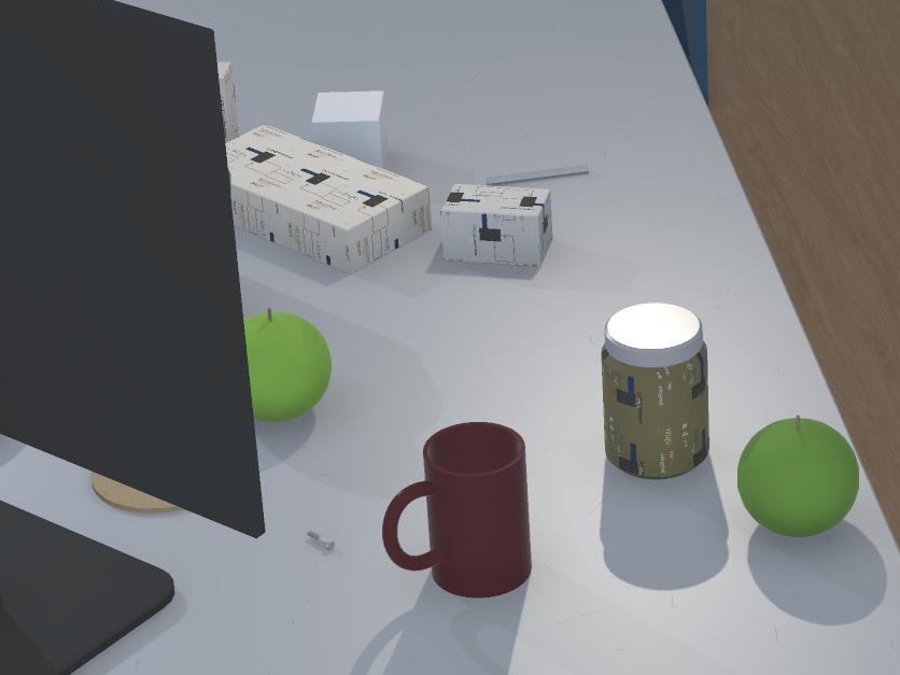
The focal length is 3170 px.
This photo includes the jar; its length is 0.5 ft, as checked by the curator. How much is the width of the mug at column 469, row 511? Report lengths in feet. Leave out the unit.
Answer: 0.4
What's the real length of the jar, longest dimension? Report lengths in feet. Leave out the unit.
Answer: 0.5
